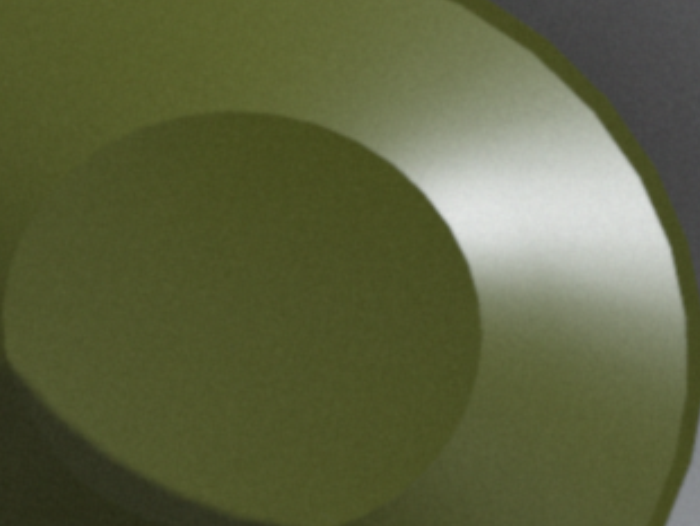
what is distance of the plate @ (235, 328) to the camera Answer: ~0.213 m
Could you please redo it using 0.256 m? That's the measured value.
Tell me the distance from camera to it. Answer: 0.256 m
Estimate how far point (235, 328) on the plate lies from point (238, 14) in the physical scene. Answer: ~0.074 m
